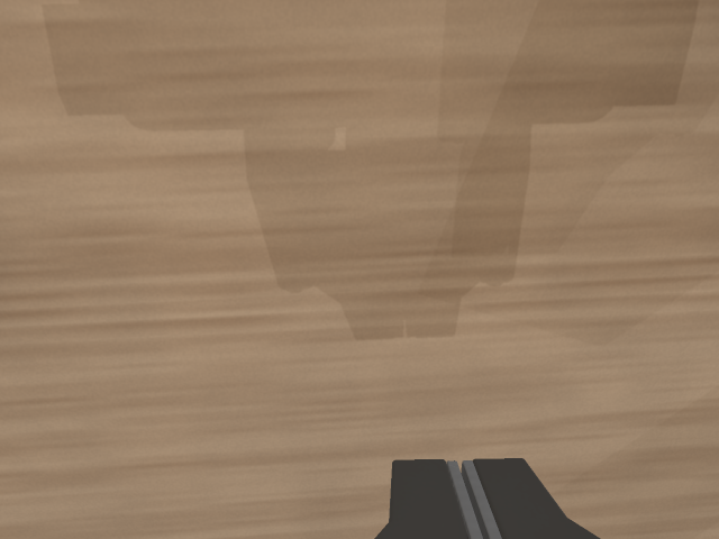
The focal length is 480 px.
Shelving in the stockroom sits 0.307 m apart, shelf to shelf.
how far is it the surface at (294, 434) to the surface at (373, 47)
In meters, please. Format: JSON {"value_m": 0.095}
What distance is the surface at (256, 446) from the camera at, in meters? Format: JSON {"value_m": 0.128}
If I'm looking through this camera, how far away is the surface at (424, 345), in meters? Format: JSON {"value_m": 0.121}
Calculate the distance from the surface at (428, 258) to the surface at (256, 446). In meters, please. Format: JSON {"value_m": 0.068}
